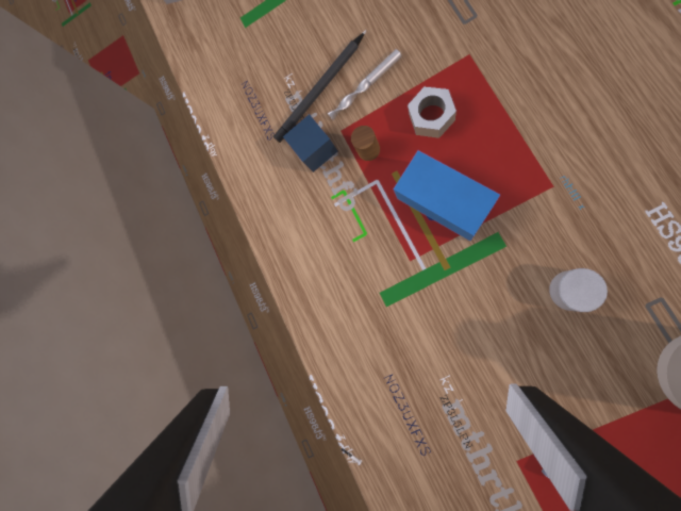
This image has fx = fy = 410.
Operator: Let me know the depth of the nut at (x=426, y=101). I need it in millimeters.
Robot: 387 millimeters or so.
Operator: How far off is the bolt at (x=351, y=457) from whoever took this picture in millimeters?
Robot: Approximately 377 millimeters.
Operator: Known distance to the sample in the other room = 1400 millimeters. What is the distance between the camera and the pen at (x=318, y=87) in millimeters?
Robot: 416 millimeters, roughly.
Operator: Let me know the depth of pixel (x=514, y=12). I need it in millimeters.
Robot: The depth is 387 millimeters.
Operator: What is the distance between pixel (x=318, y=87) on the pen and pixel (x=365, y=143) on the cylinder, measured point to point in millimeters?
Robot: Looks like 93 millimeters.
